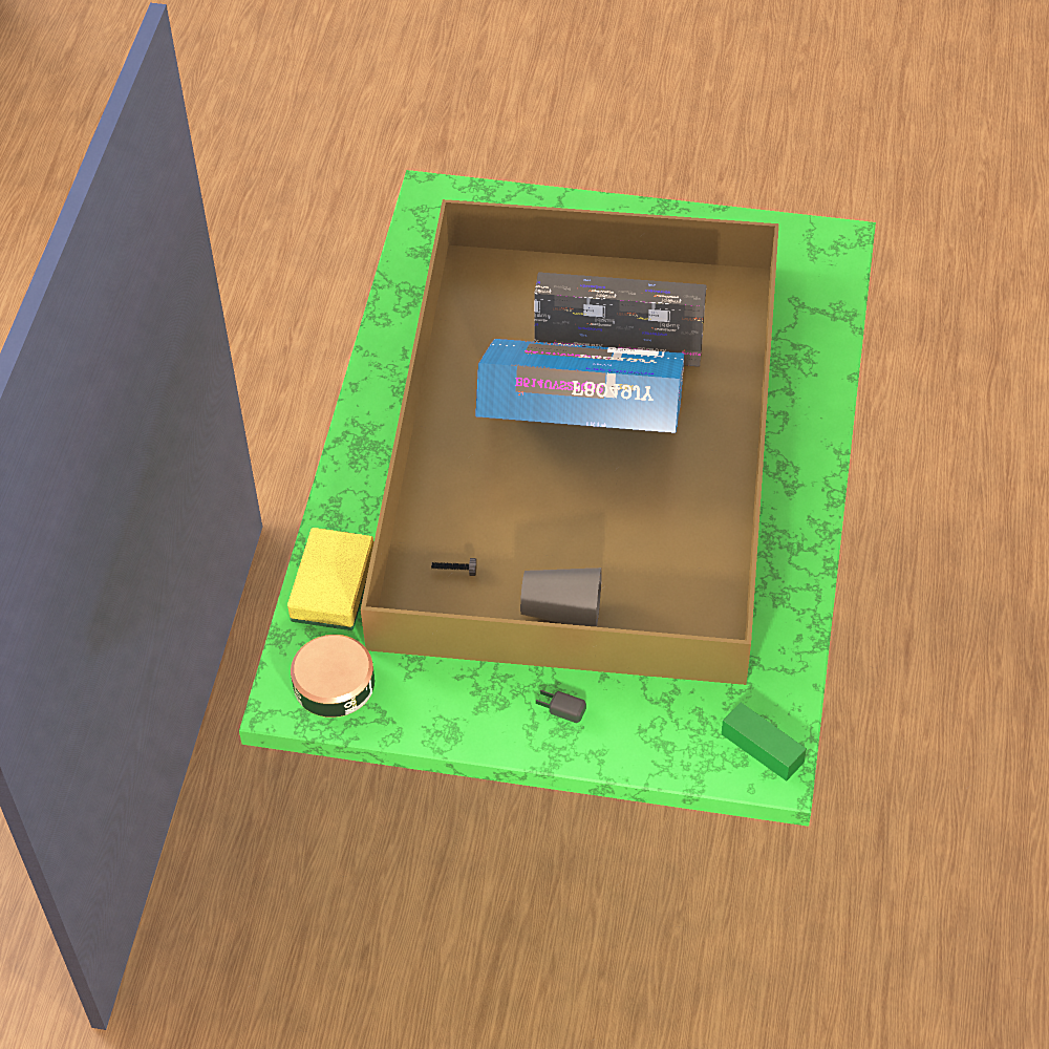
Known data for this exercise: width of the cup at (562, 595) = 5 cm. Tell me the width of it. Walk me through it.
Real size ~ 5.0 cm (your figure)
Answer: 5.0 cm
